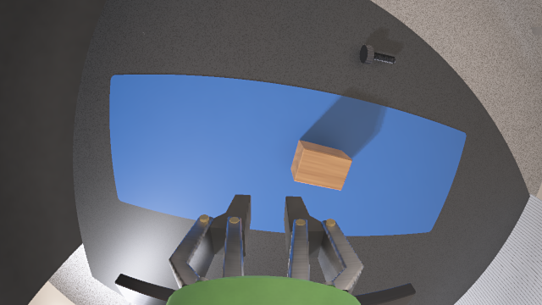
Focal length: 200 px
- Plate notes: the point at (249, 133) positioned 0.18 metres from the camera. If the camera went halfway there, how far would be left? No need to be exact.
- 0.09 metres
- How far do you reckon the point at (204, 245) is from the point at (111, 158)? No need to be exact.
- 0.21 metres
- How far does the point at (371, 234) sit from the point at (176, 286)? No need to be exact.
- 0.29 metres
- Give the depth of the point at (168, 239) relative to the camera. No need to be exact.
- 0.22 metres
